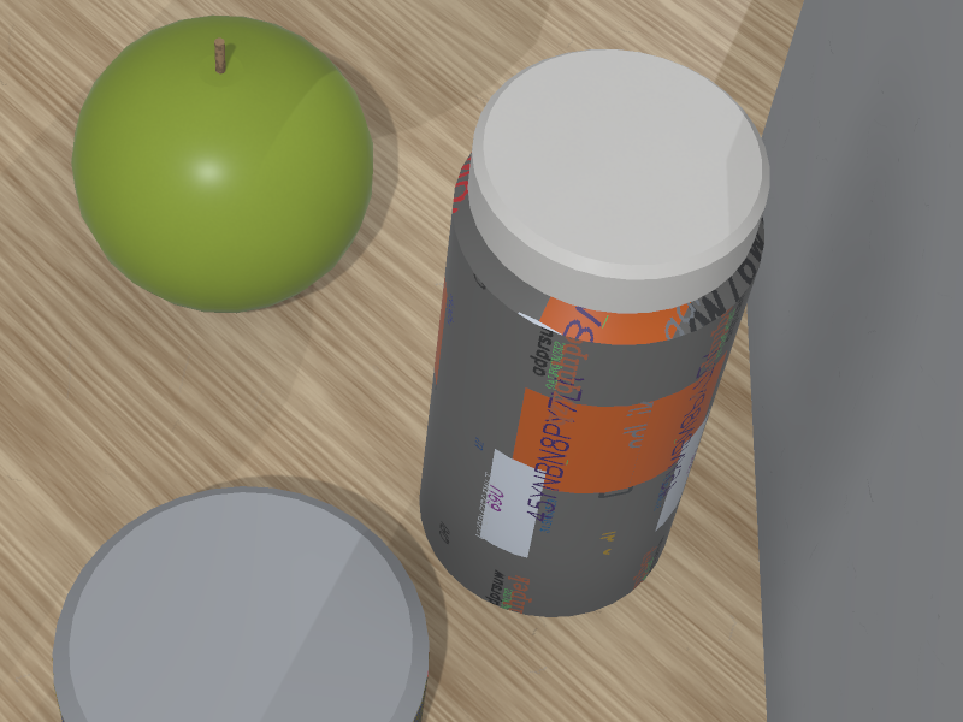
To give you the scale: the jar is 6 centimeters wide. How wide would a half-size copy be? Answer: 3 centimeters.
